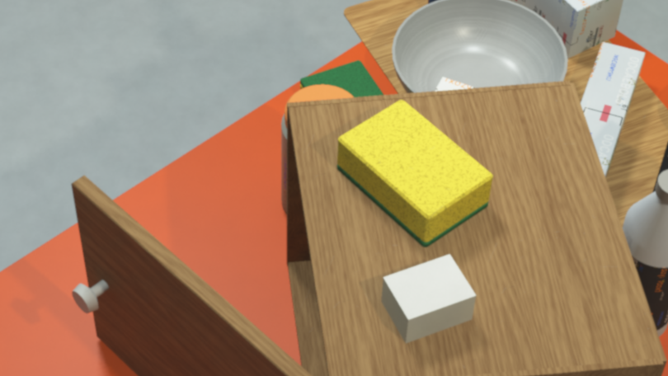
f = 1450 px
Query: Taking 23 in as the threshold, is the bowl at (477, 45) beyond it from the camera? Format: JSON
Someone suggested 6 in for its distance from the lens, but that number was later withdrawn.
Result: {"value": true}
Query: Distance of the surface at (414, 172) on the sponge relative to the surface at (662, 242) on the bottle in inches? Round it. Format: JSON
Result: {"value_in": 10}
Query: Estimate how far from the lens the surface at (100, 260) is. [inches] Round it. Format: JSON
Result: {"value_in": 49}
